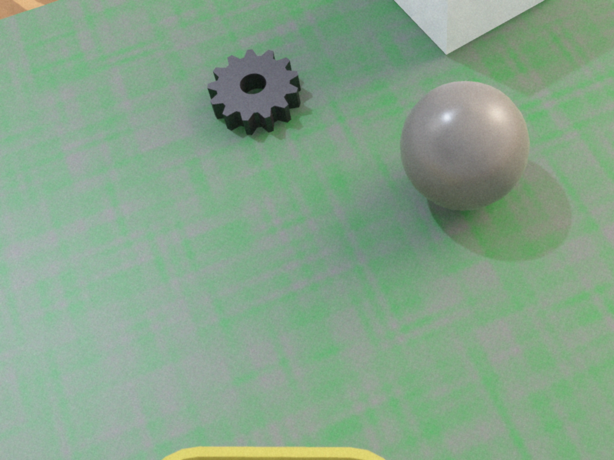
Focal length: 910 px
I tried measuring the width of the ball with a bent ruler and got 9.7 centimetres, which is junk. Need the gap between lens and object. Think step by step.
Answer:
Real size: about 4.1 cm
Opposite edges: (407, 174), (522, 116)
Size in the image = sqrt((522 - 407)^2 + (174 - 116)^2) = 129 px
Depth = focal length * real size / size in the image = 910 * 4.1 / 129 = 28.9 cm
